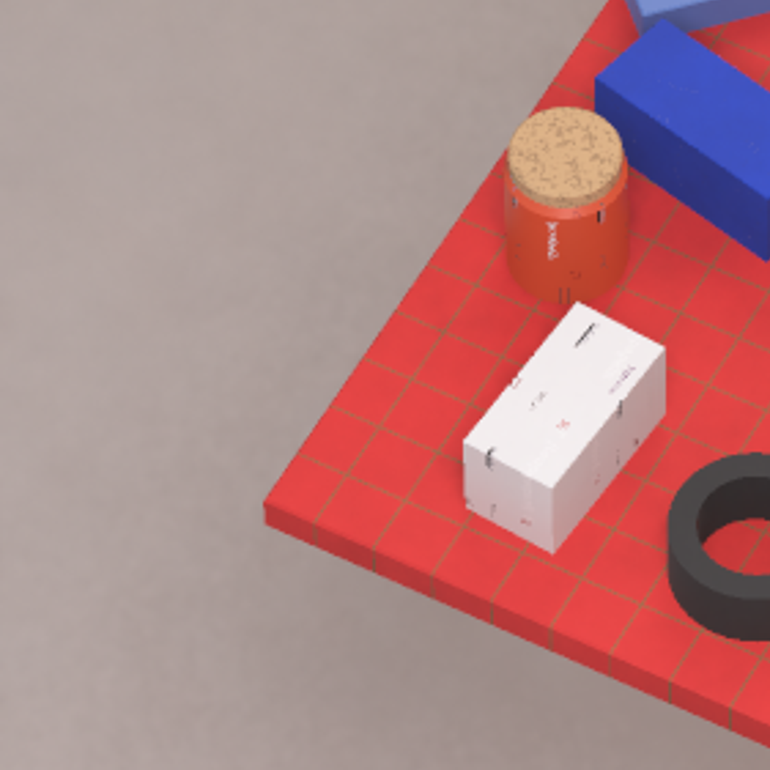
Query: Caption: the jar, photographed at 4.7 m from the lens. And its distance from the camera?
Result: That's 4.7 m.
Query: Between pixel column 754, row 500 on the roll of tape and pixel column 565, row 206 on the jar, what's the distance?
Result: I get 0.23 m.
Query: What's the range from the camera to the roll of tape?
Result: It's 4.67 m away.
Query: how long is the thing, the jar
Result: 0.13 m.
